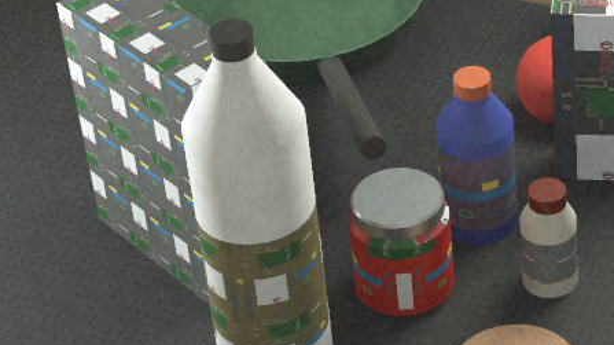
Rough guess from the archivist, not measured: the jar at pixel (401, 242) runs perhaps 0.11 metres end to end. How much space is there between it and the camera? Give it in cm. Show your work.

Real size ~ 11.5 cm
Endpoints: (395, 168), (406, 314)
Size in the image = sqrt((406 - 395)**2 + (314 - 168)**2) = 146 px
Focal length ~ 2060 px
Distance = focal length * real size / size in the image = 2060 * 11.5 / 146 = 162.3 cm
